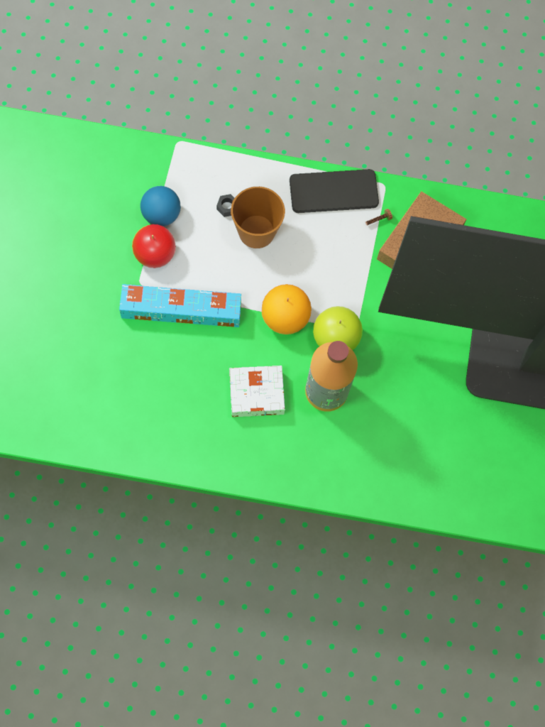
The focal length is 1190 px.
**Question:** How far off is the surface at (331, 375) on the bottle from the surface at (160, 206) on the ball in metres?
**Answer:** 0.42

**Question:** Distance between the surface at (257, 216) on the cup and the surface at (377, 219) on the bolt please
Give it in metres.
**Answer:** 0.2

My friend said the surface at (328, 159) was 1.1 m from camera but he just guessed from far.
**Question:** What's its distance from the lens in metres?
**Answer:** 2.87

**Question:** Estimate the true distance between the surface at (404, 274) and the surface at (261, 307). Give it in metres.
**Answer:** 0.32

